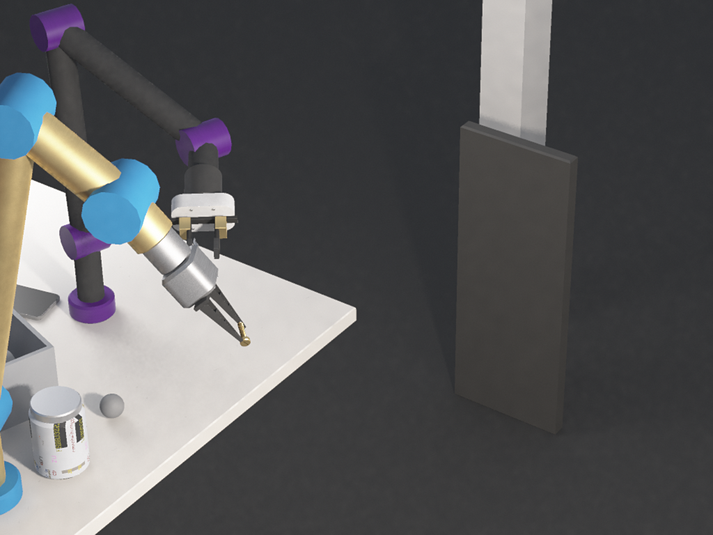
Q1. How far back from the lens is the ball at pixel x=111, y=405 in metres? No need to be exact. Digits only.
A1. 3.3

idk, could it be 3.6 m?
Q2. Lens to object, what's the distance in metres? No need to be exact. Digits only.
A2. 3.3

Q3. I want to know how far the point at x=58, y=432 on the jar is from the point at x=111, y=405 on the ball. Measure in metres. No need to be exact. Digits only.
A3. 0.2

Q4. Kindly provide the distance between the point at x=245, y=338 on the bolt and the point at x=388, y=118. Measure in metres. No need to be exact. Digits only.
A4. 3.1

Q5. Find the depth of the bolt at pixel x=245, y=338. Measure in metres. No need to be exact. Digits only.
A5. 2.9

